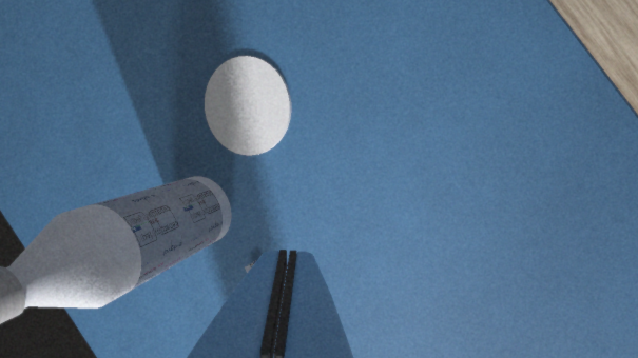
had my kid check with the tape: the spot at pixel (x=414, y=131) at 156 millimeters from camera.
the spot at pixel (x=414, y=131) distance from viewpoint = 156 millimeters
